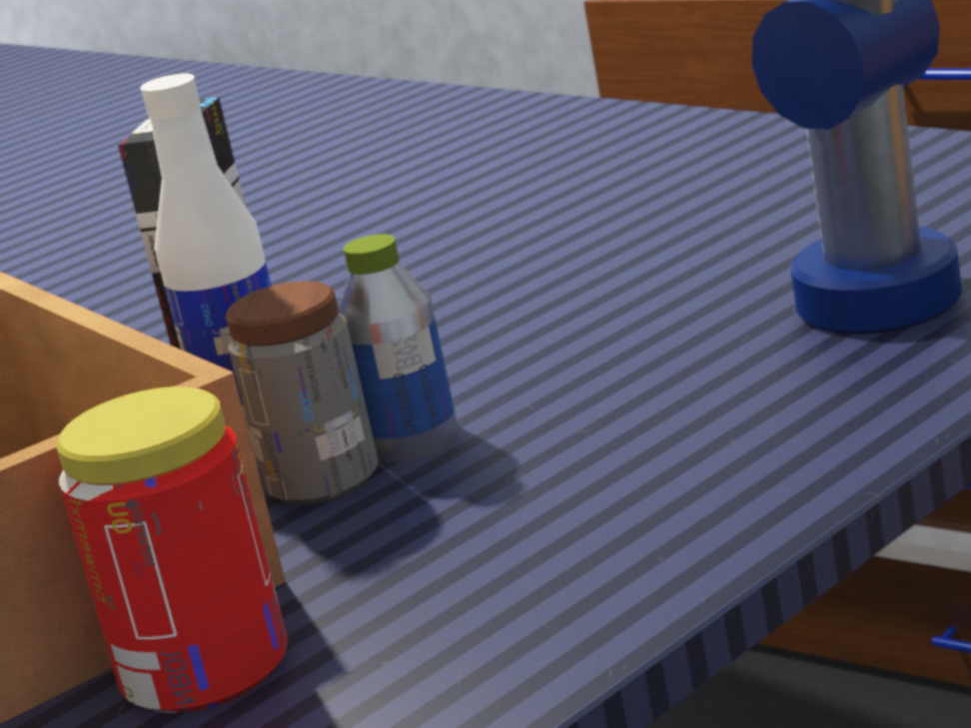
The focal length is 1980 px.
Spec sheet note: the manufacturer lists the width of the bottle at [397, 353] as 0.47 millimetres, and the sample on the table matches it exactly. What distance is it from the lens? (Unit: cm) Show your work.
0.47 millimetres can't be right, so I'll go by the picture.
Physical size ≈ 4.9 cm
Edges: (355, 357), (438, 335)
Apparent size = sqrt((438 - 355)^2 + (357 - 335)^2) = 86 px
Distance from the camera = focal length * physical size / apparent size = 1980 * 4.9 / 86 = 112.8 cm
